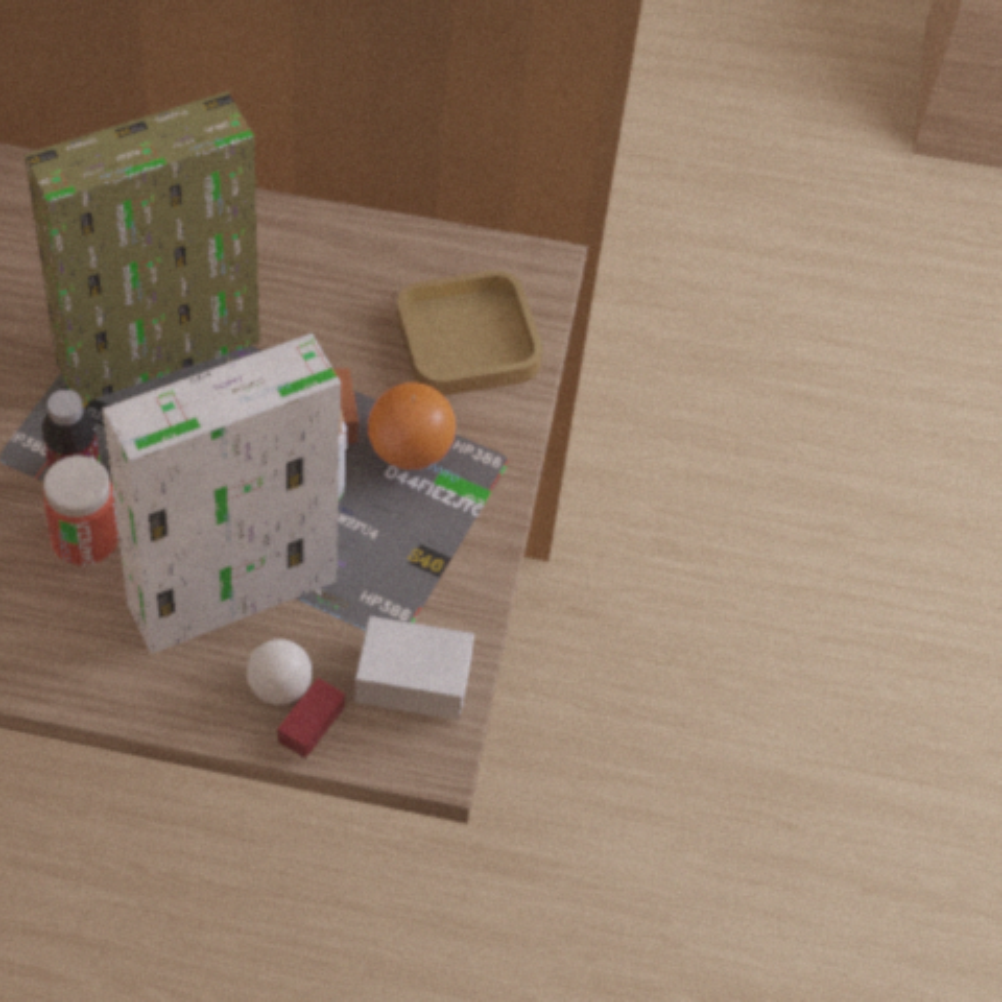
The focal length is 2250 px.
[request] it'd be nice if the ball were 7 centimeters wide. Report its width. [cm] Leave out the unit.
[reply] 5
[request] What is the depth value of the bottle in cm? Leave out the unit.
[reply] 203
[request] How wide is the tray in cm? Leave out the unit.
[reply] 13
